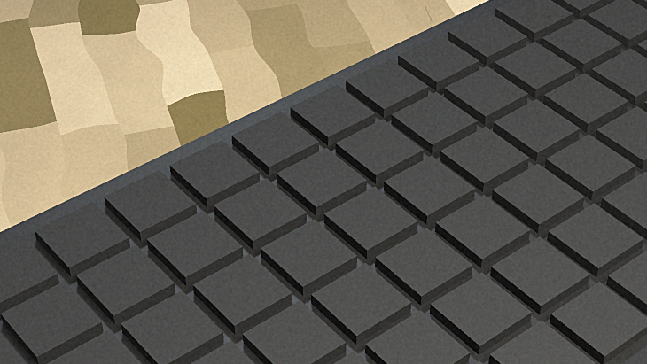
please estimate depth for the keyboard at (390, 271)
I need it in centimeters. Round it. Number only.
28
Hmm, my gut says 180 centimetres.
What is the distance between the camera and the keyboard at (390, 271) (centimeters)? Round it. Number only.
28
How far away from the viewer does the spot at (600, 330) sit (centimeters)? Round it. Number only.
27
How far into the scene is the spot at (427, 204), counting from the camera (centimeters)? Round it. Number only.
30
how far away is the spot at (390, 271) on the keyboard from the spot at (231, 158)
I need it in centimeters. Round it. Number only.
5
